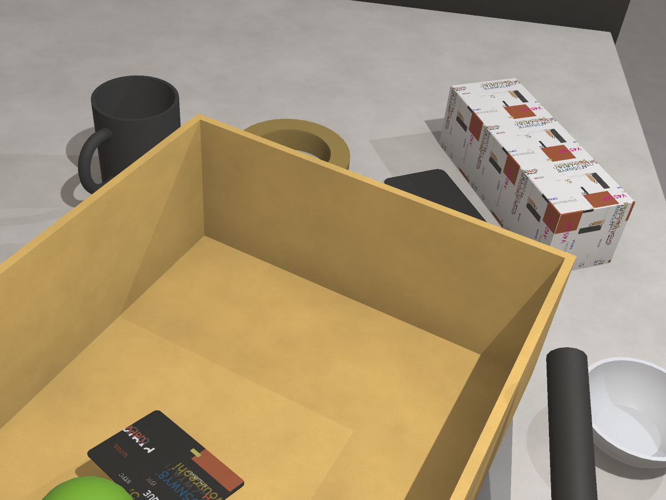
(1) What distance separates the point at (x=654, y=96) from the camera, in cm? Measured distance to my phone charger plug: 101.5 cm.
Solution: 259.5
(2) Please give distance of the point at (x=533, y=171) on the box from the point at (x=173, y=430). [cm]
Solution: 37.2
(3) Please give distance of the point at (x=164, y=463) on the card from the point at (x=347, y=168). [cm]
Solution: 35.7
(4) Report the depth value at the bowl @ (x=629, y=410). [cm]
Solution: 58.5
